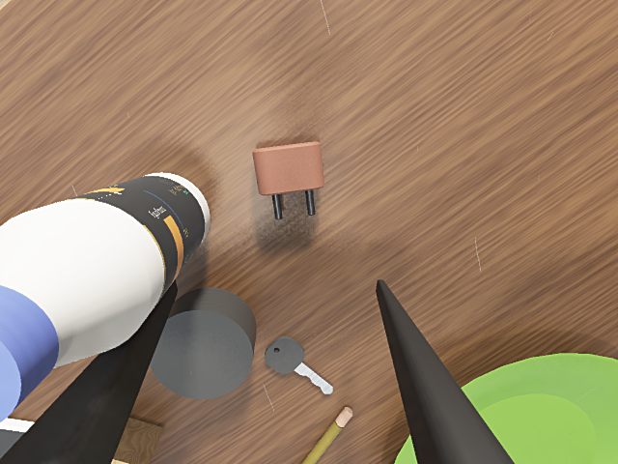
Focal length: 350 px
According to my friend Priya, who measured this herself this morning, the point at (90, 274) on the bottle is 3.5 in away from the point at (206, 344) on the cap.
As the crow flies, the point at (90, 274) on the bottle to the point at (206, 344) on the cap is 3.5 in.
